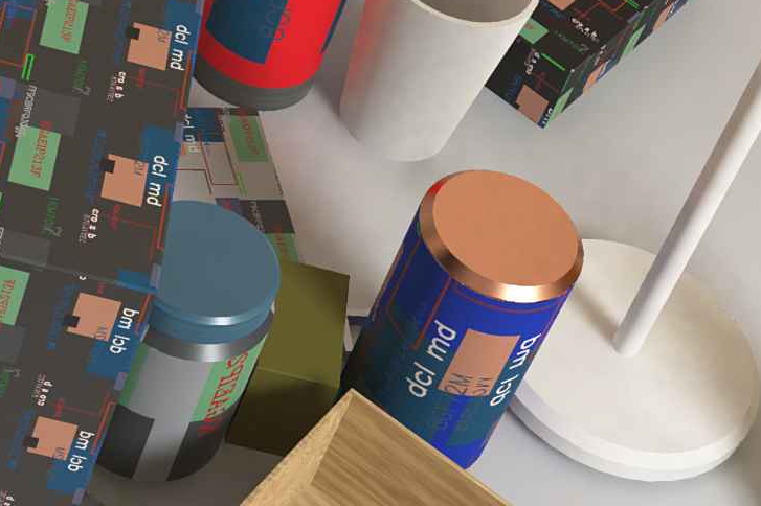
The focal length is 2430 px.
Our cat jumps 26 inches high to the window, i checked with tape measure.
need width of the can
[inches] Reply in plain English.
For the can, the width is 2.5 inches.
